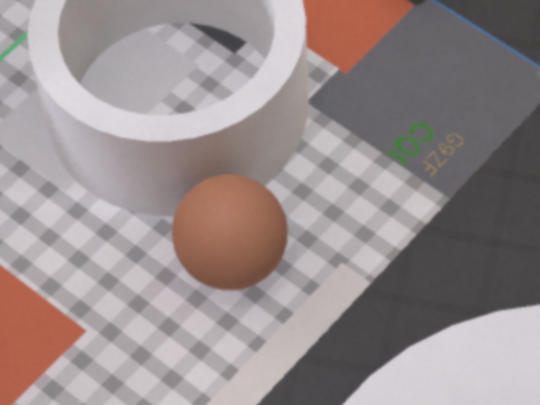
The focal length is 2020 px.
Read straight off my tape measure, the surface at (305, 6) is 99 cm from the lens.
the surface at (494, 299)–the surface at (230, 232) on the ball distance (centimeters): 13
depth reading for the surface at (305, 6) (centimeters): 99
